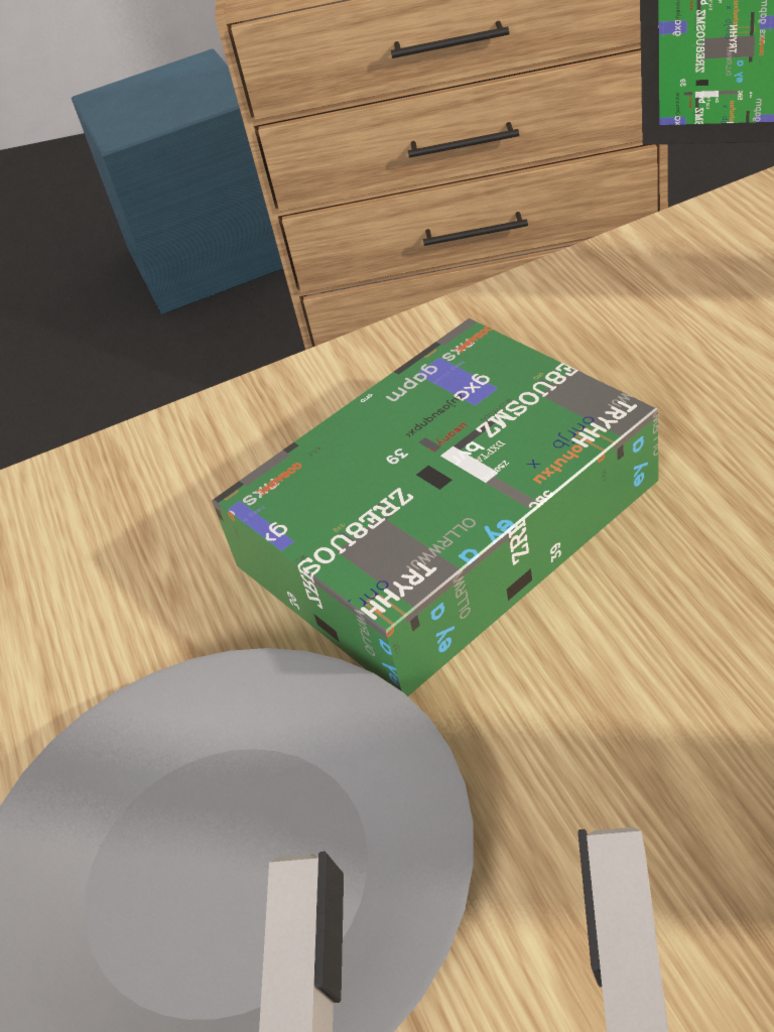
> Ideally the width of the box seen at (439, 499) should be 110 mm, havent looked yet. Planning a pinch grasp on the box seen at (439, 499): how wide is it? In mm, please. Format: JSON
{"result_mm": 186}
